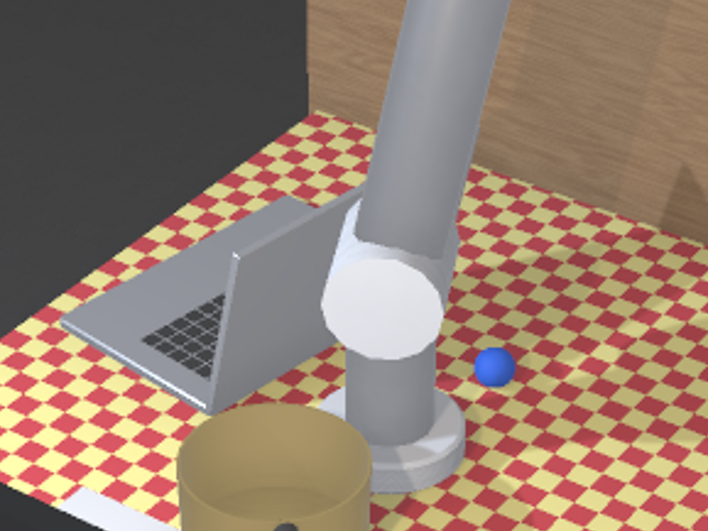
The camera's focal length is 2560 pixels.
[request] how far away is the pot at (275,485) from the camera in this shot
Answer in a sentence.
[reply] The pot at (275,485) has a depth from the camera of 2.33 metres.
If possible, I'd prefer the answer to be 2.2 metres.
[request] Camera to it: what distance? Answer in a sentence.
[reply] The pot at (275,485) is at a depth of 2.33 metres.
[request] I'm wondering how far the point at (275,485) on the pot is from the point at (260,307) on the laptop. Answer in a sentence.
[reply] The direct distance between the point at (260,307) on the laptop and the point at (275,485) on the pot works out to 0.17 metres.
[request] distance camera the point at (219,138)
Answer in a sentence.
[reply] The depth of the point at (219,138) is 4.16 metres.
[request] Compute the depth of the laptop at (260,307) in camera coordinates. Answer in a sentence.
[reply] The camera sees the laptop at (260,307) at a depth of 2.37 metres.
